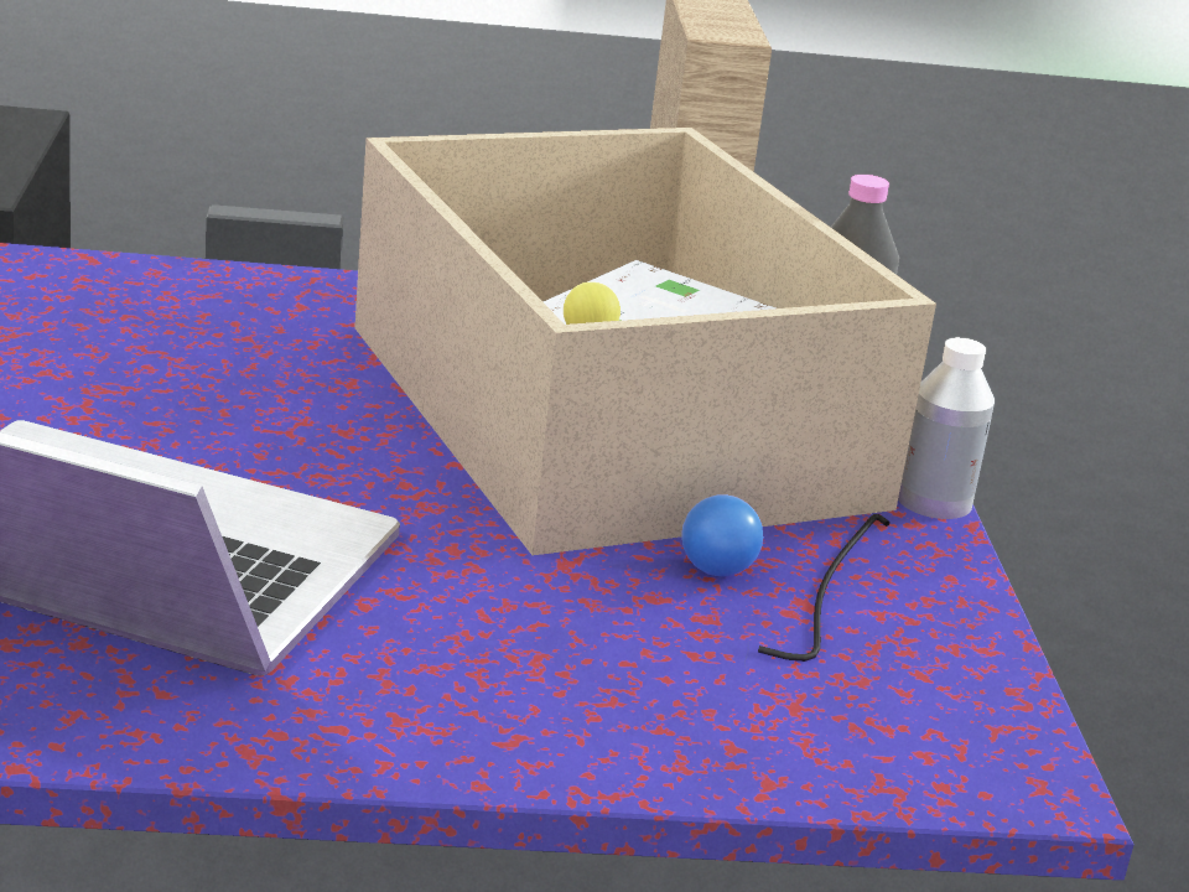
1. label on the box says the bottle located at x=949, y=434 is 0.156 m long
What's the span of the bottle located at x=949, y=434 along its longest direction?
0.156 m
